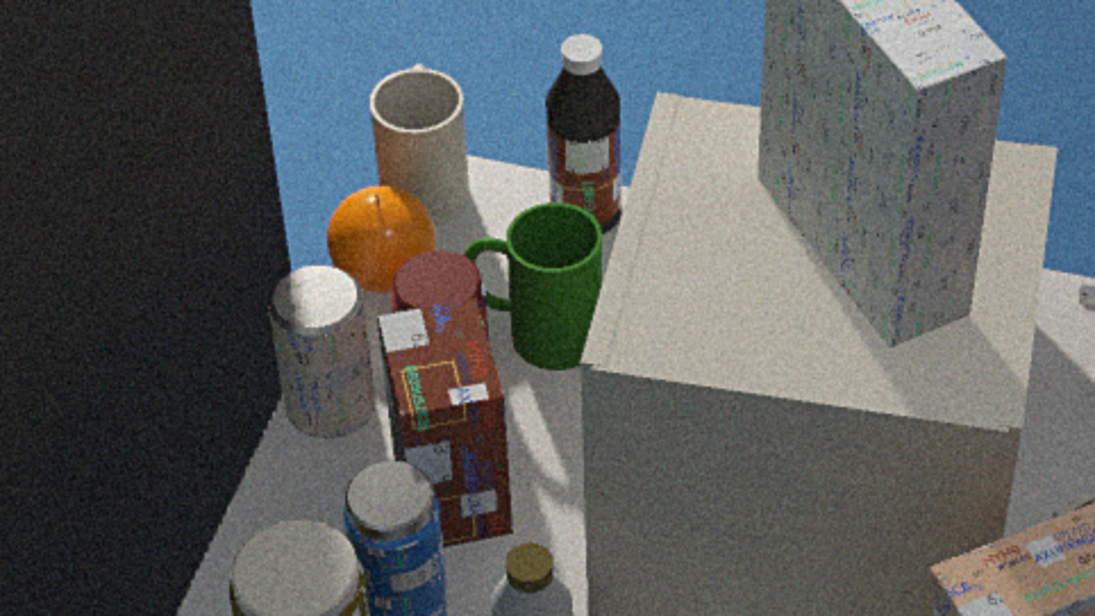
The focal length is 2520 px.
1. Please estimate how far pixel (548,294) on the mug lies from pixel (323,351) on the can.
As the crow flies, pixel (548,294) on the mug to pixel (323,351) on the can is 0.17 metres.
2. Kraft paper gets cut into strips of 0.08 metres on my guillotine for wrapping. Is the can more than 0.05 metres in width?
yes
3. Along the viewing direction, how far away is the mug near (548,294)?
Relative to the camera, the mug near (548,294) sits at a depth of 1.83 metres.
